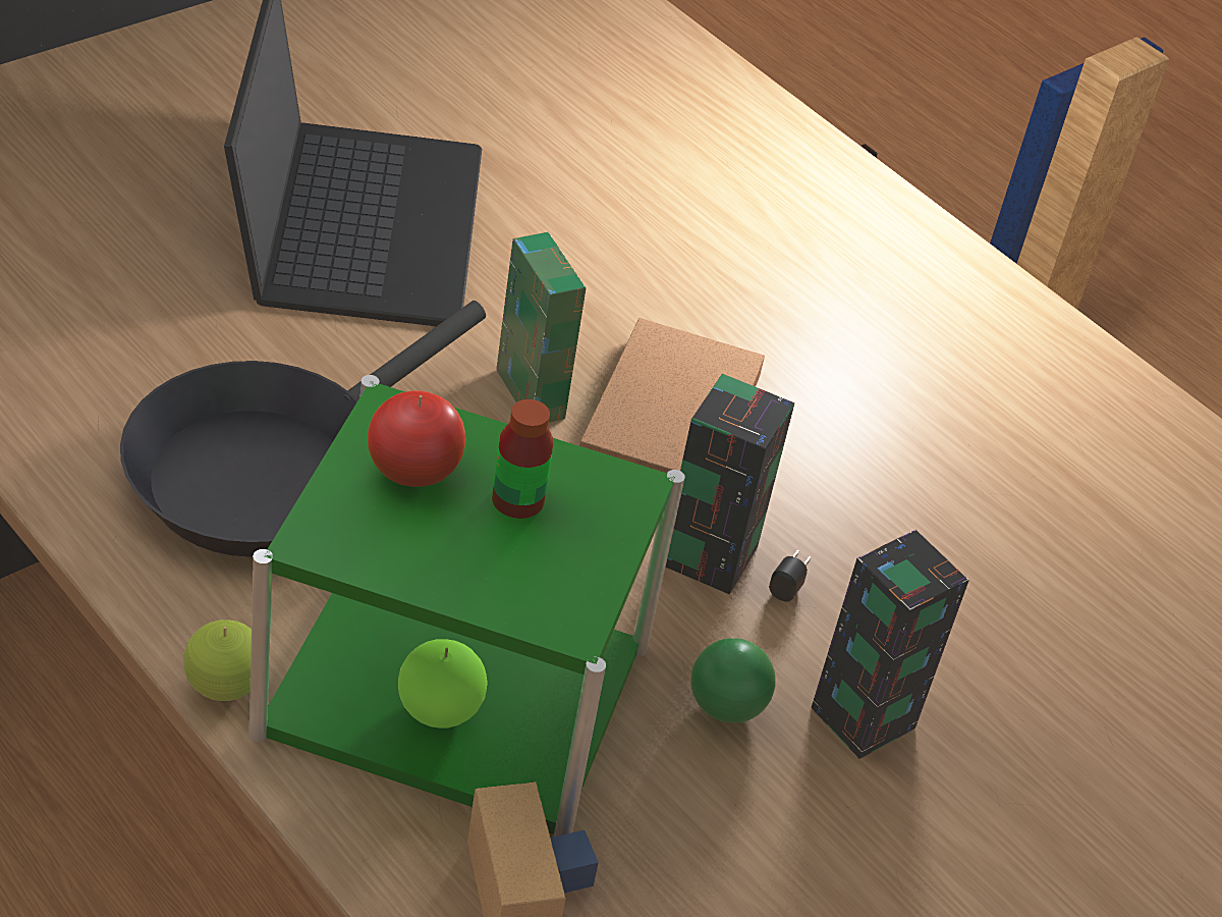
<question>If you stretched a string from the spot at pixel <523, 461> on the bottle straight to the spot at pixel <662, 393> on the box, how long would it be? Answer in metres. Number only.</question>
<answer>0.48</answer>
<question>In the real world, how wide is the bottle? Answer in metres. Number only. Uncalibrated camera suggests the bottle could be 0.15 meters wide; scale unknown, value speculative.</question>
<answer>0.04</answer>
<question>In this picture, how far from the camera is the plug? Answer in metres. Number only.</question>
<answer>1.98</answer>
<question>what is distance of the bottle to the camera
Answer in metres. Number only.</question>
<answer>1.68</answer>
